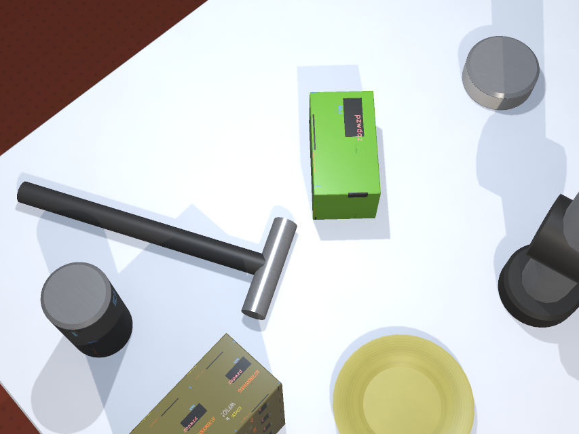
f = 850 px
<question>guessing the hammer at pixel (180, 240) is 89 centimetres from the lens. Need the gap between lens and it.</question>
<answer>91.8 centimetres</answer>
